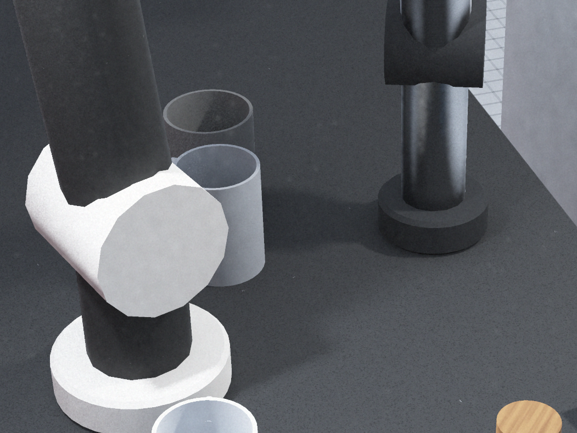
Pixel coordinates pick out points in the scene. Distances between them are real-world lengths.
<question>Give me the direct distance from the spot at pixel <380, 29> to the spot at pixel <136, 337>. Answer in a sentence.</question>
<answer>From the spot at pixel <380, 29> to the spot at pixel <136, 337> it is 0.68 metres.</answer>
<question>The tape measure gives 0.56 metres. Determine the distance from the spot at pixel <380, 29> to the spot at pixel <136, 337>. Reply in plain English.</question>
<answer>Straight-line distance, the spot at pixel <380, 29> to the spot at pixel <136, 337>: 0.56 metres.</answer>
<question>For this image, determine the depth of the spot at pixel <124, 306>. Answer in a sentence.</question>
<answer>Measured from the camera, the spot at pixel <124, 306> is 0.93 metres away.</answer>
